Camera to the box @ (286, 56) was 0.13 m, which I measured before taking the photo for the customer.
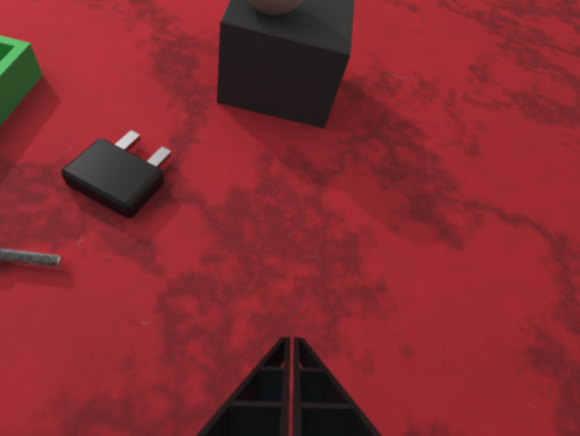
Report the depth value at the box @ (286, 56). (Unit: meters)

You said it's 0.13 m.

